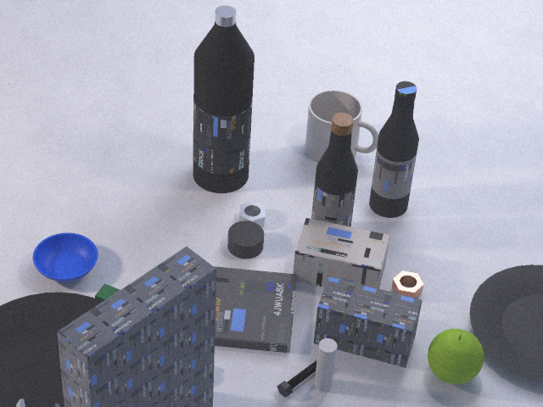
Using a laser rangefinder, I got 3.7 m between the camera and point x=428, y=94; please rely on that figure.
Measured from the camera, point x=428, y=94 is 3.7 m away.
